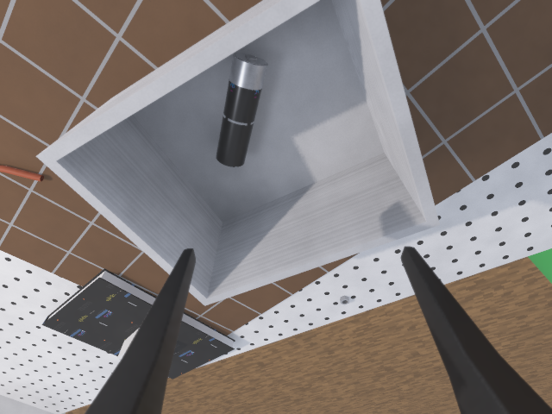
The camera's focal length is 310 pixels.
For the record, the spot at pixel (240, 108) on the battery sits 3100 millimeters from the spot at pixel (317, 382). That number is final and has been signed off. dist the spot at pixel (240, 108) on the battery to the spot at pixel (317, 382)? 3100 millimeters.
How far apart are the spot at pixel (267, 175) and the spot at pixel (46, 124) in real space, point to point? 205 millimeters.
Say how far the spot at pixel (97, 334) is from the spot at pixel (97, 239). 189 millimeters.
